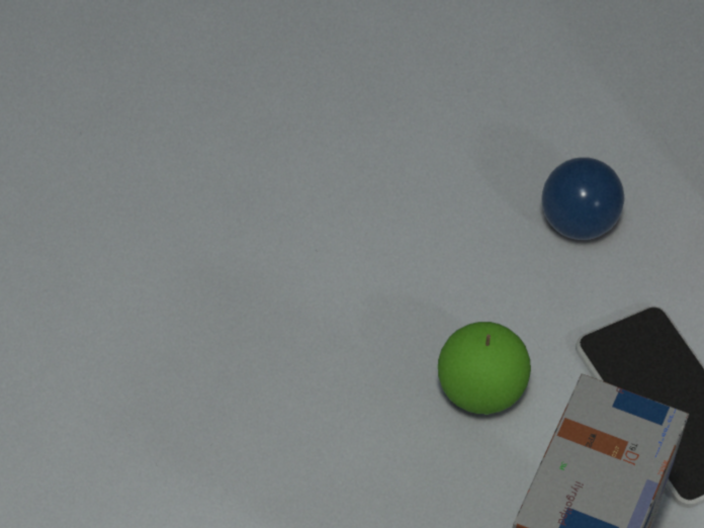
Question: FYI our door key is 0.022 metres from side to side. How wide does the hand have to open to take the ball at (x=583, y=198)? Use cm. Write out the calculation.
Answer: Depth ≈ 129.9 cm
Edges: (554, 227), (612, 168)
Size in pixels = sqrt((612 - 554)^2 + (227 - 168)^2) = 83 px
Focal length ≈ 1910 px
Real size = depth * size in pixels / focal length = 129.9 * 83 / 1910 = 5.6 cm
